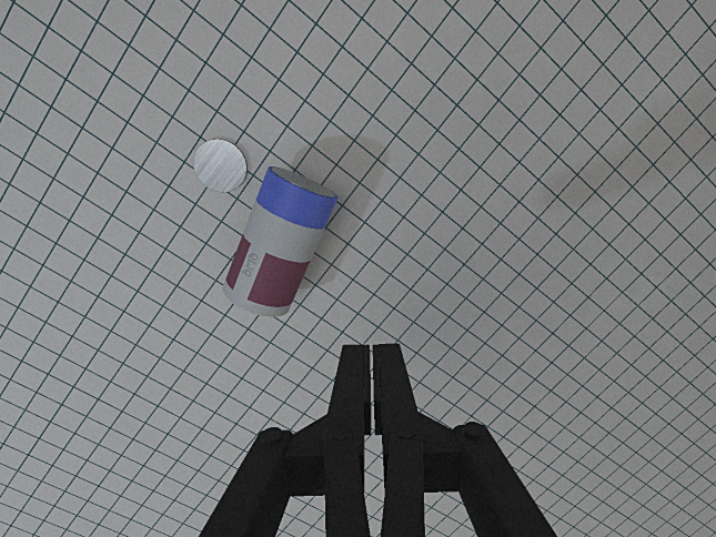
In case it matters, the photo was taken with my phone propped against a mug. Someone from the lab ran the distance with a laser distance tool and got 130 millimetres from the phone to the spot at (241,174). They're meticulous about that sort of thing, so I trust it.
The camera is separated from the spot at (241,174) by 130 millimetres.
